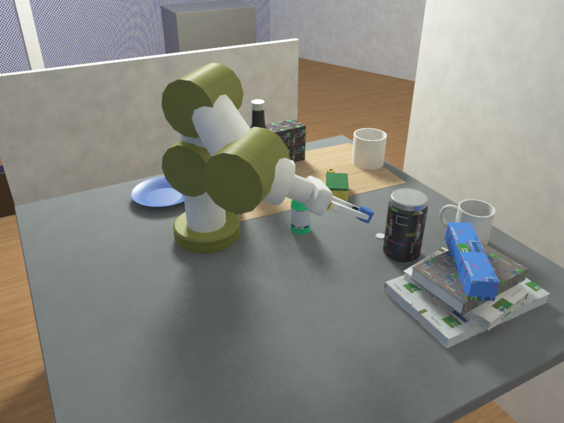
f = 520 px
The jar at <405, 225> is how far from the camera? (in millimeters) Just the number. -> 1009
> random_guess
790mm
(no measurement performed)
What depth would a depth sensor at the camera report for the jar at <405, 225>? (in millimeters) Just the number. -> 1009
